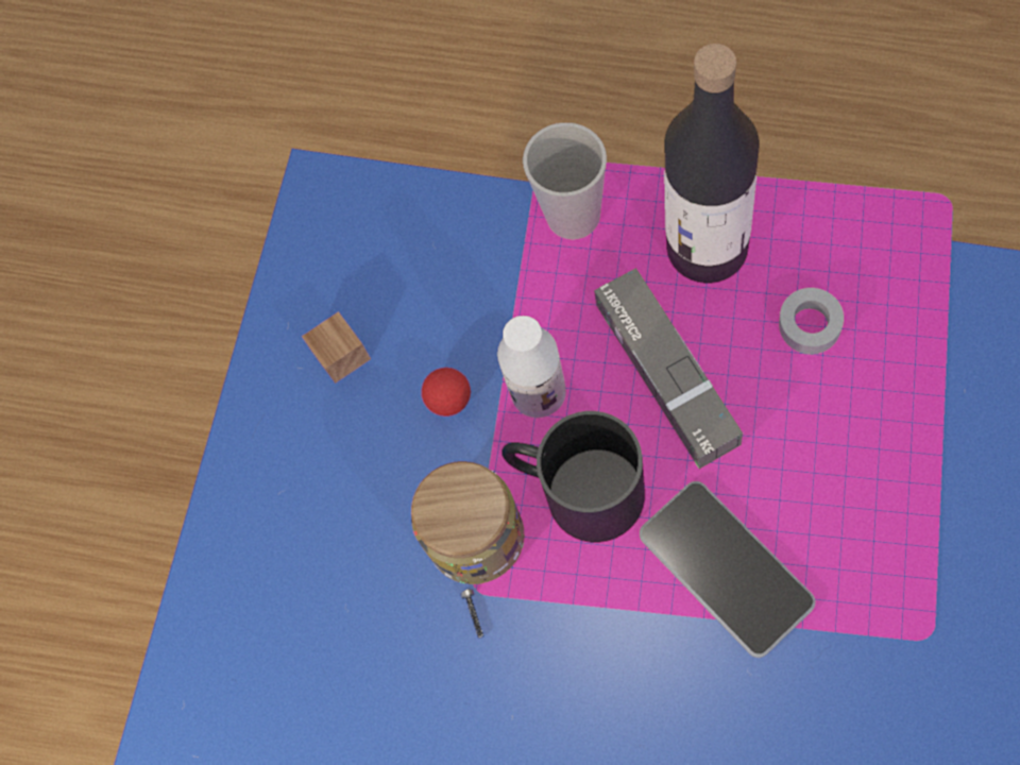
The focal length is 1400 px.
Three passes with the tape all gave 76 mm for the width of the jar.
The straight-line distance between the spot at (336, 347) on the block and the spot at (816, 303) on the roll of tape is 406 mm.
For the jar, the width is 76 mm.
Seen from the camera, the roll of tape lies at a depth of 1198 mm.
